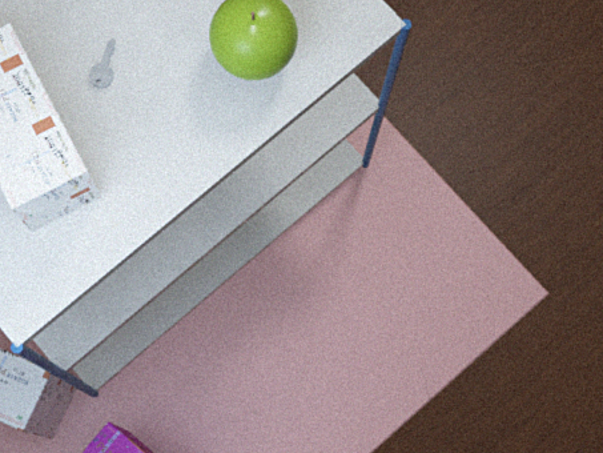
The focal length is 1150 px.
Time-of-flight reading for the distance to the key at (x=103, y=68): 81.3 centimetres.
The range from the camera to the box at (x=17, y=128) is 73.6 centimetres.
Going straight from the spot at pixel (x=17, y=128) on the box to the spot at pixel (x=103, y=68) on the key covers 10.1 centimetres.
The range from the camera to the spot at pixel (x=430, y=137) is 199.6 centimetres.
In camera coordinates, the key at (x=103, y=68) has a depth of 81.3 centimetres.
